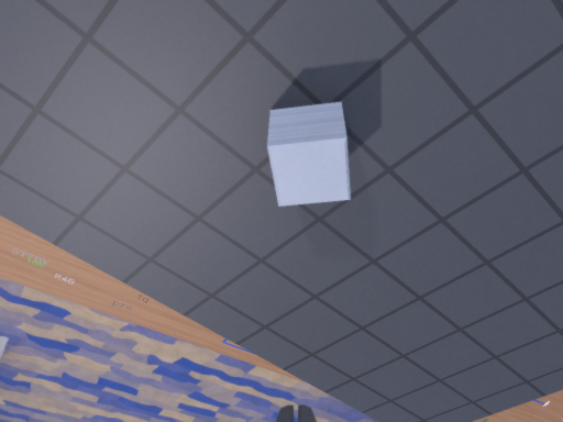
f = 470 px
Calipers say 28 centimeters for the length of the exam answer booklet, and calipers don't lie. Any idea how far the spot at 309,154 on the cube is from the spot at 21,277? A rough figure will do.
Around 20 centimeters, point to point.
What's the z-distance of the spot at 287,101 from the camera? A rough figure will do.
19 centimeters.
